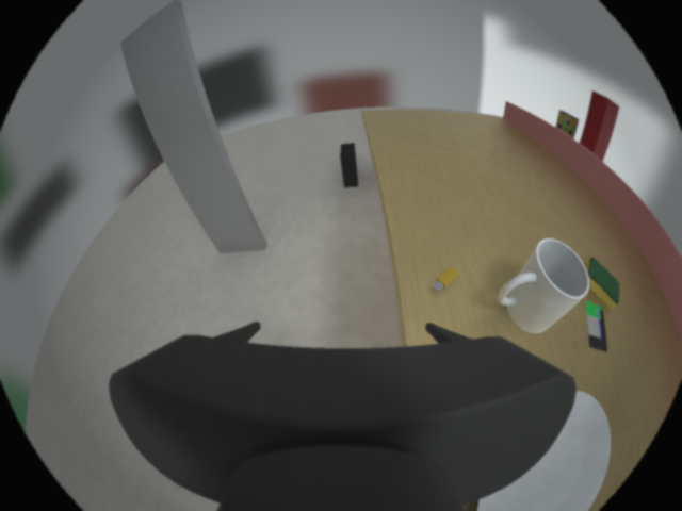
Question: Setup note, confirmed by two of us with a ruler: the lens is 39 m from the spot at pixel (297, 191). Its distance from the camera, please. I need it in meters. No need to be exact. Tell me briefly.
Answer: Roughly 1.72 m. The 39 m figure must have the wrong number or unit.

